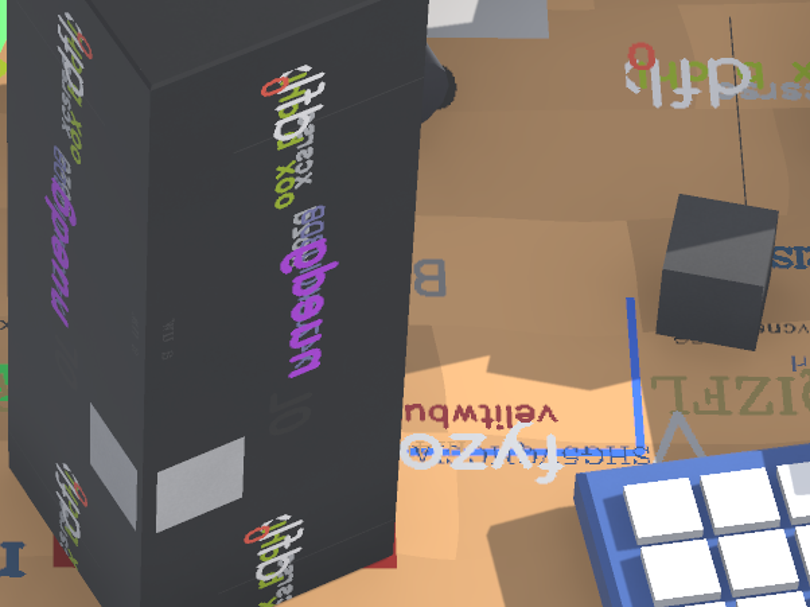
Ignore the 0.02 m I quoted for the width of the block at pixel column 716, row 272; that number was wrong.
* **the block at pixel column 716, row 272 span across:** 0.03 m.
